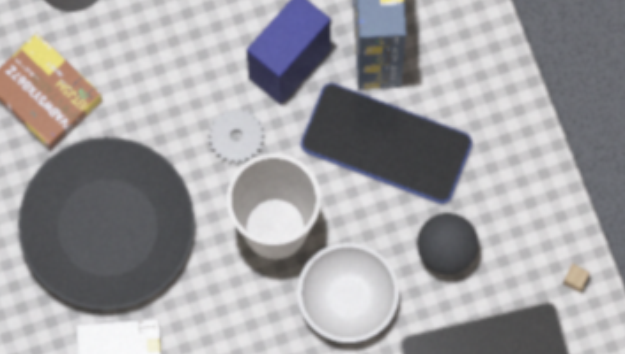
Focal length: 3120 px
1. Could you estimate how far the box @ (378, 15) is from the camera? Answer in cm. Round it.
273 centimetres
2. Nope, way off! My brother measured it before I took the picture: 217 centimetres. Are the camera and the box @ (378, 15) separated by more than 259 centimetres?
No
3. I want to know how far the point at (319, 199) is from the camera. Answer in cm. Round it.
219 centimetres
